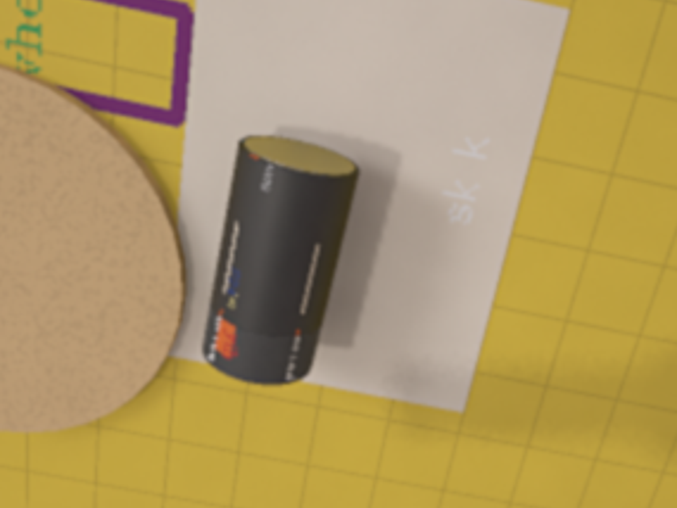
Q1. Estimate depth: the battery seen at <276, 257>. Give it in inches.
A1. 6.4 in

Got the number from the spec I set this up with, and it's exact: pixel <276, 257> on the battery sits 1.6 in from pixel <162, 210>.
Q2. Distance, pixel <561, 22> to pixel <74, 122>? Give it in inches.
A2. 4.6 in

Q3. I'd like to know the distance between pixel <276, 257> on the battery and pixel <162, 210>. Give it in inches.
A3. 1.6 in

